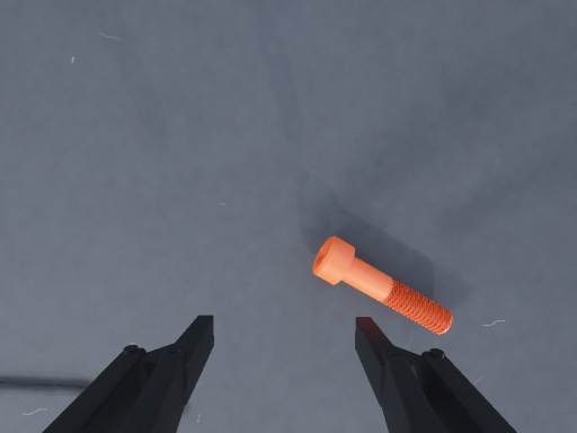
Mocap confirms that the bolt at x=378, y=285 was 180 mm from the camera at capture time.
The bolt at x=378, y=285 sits 180 mm from the camera.
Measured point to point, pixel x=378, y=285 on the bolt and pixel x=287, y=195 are 73 mm apart.
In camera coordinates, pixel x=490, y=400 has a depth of 210 mm.
